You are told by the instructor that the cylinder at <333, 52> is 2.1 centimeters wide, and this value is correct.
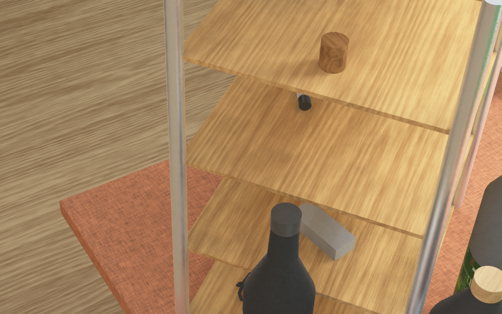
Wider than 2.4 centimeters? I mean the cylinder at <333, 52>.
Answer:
No.
